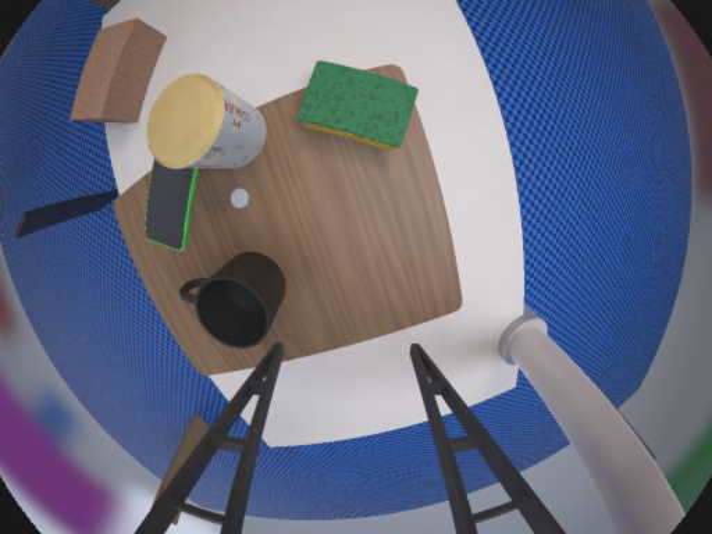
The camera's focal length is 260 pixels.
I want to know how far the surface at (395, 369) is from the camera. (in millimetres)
~348 millimeters
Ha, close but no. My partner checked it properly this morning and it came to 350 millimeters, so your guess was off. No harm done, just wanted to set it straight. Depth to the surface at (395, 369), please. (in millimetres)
350 millimeters
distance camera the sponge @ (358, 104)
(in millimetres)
~197 millimeters
